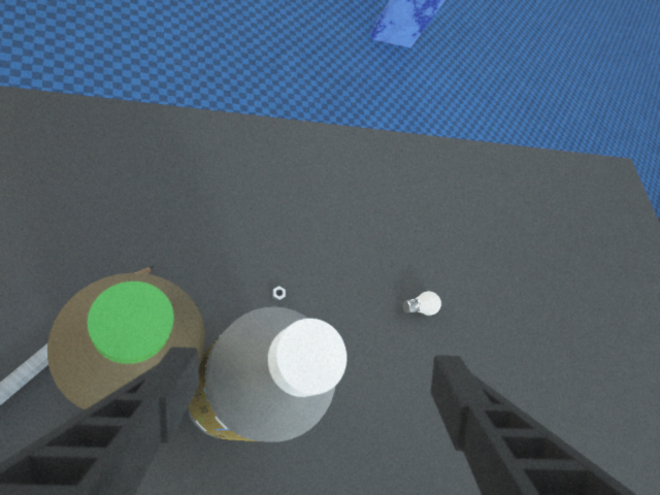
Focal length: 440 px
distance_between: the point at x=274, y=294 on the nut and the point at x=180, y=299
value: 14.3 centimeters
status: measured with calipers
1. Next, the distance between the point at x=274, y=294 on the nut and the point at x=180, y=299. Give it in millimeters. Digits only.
143
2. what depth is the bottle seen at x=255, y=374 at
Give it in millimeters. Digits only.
190
